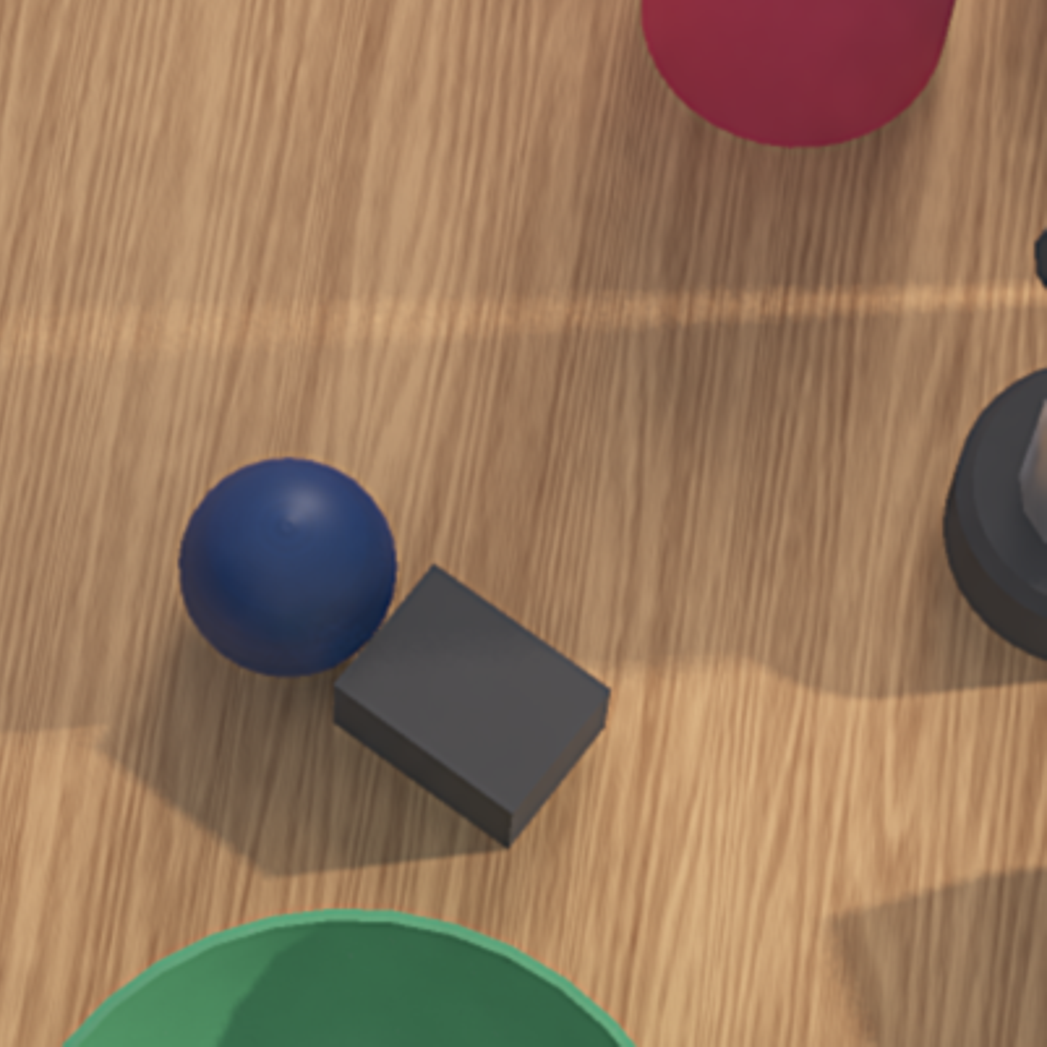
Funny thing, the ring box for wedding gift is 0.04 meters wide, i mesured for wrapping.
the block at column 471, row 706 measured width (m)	0.06
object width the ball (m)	0.06
